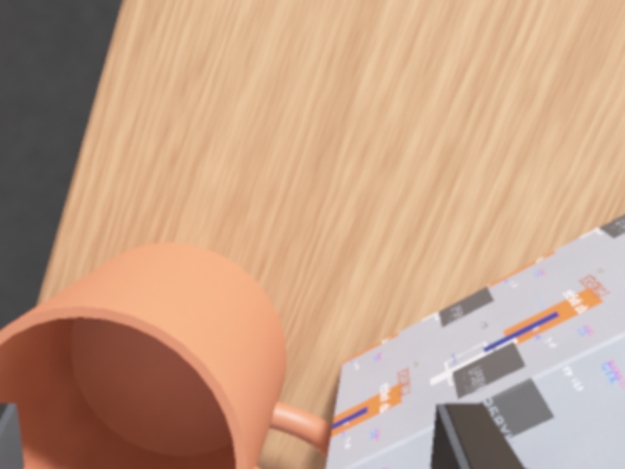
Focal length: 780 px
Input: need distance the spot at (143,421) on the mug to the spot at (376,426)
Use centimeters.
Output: 12.2 cm.
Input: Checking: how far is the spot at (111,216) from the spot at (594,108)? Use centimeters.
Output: 18 cm.
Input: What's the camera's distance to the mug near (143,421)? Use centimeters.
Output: 30.9 cm.
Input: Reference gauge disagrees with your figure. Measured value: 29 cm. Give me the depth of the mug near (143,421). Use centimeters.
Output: 29 cm.
